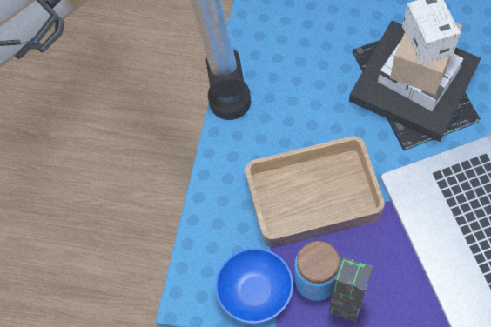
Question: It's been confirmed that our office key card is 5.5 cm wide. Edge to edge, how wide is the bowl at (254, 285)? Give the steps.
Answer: Depth ≈ 122.4 cm
Edge pixels: (227, 312), (281, 258)
Apparent span = √((281 − 227)² + (312 − 258)²) = 76 px
Focal length ≈ 730 px
Real span = depth × apparent span ÷ focal length = 122.4 × 76 ÷ 730 = 12.7 cm
